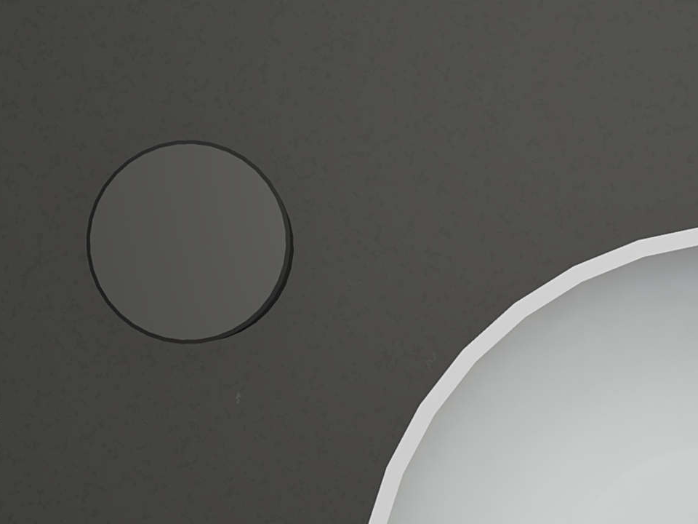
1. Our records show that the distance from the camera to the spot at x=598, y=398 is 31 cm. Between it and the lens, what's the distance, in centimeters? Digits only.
31
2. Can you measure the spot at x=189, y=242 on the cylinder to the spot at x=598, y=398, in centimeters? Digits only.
7.8
